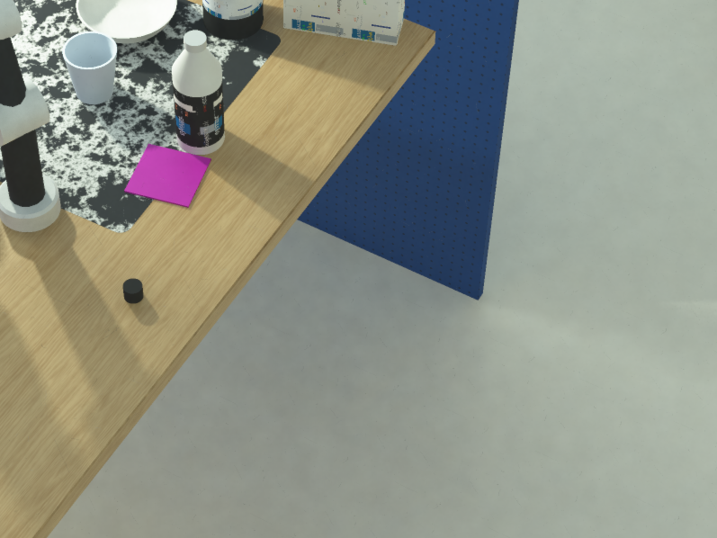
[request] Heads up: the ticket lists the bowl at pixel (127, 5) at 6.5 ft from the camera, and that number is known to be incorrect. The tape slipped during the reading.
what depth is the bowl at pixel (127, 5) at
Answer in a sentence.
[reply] The distance from the camera to the bowl at pixel (127, 5) is 9 ft.
